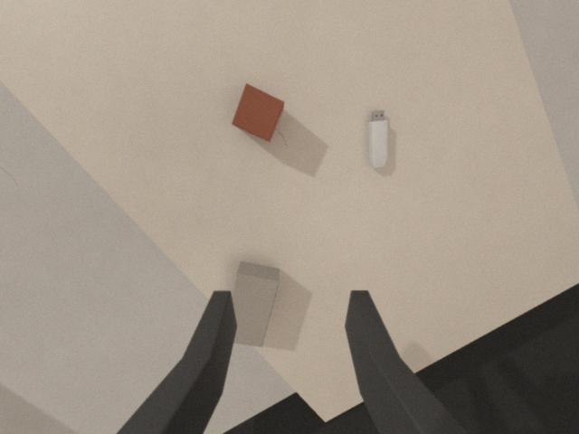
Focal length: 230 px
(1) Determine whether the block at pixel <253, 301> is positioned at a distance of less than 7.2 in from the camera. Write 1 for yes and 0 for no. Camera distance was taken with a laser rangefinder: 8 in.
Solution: 0
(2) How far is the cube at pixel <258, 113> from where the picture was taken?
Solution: ~6.3 in.
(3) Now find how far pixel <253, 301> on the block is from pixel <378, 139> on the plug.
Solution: ~6.7 in.
